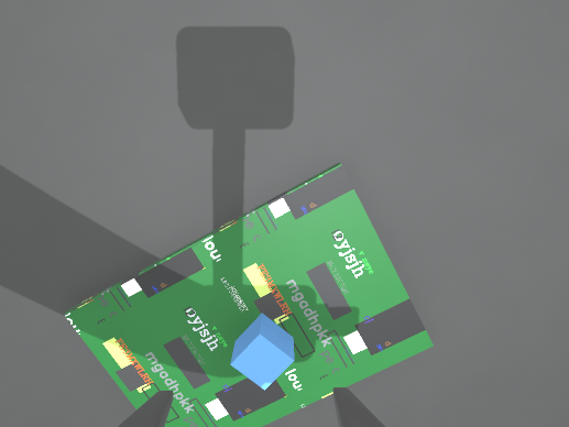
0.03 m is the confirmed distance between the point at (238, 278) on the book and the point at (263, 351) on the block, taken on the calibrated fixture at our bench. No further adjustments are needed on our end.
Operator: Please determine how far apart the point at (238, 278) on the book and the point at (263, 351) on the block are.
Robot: 0.03 m.
